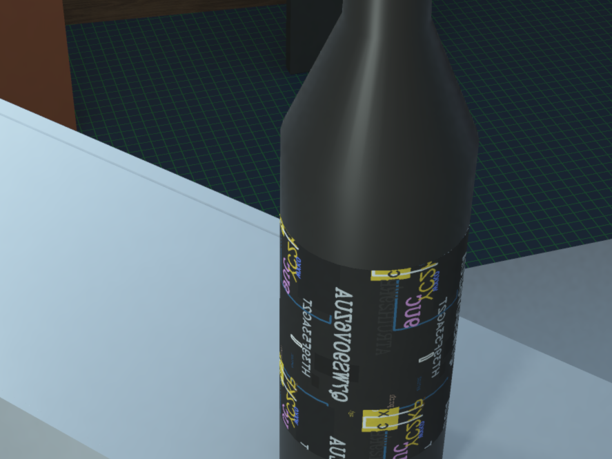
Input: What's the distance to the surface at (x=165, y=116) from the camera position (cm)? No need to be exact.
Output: 336cm
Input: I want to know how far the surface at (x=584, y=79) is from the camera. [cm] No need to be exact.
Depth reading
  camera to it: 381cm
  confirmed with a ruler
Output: 381cm
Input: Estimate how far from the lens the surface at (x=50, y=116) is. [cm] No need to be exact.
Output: 349cm
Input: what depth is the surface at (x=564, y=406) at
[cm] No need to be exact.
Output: 71cm
